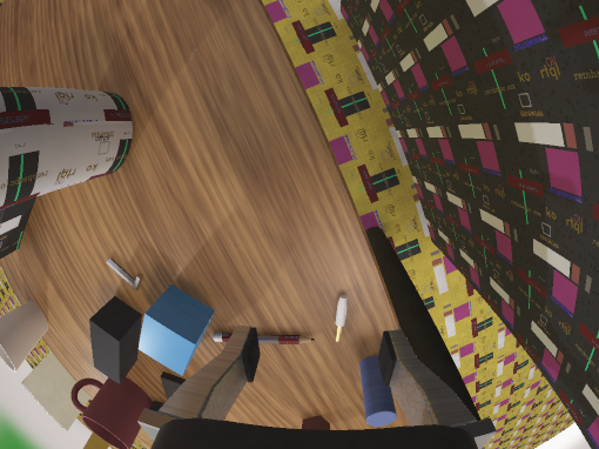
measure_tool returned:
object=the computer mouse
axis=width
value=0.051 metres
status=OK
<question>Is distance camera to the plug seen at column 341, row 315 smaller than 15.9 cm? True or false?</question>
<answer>false</answer>
